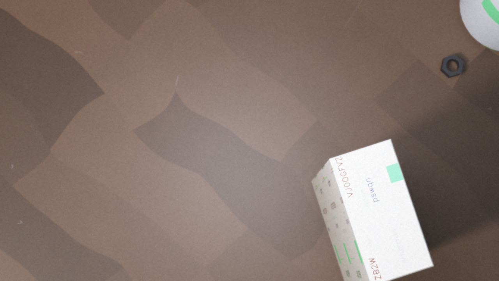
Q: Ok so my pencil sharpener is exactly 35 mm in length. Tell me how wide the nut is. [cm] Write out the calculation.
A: Depth ≈ 89.9 cm
Edge pixels: (443, 58), (460, 73)
Size in the image = √((460 − 443)² + (73 − 58)²) = 23 px
Focal length ≈ 1120 px
Physical size = depth × size in the image ÷ focal length = 89.9 × 23 ÷ 1120 = 1.8 cm
